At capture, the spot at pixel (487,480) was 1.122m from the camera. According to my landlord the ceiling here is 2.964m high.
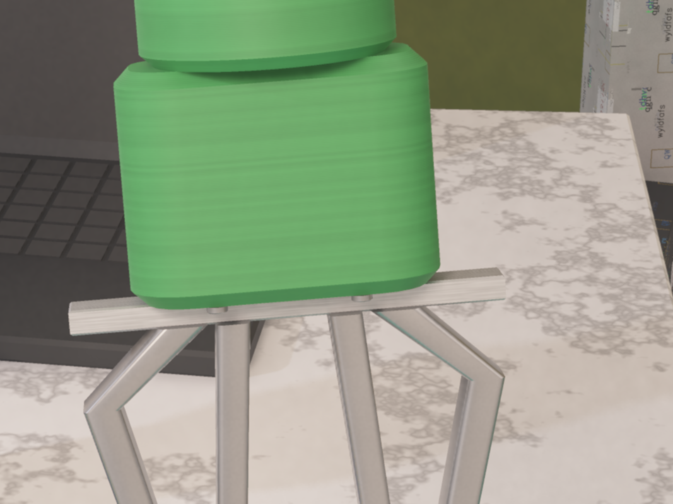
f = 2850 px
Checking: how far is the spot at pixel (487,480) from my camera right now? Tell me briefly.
1.122m, going by the figure you gave.

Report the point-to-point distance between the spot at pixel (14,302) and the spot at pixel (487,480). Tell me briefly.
I get 0.238m.

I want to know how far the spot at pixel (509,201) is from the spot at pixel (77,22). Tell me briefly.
0.227m

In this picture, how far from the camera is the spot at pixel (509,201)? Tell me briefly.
The camera is 1.379m from the spot at pixel (509,201).

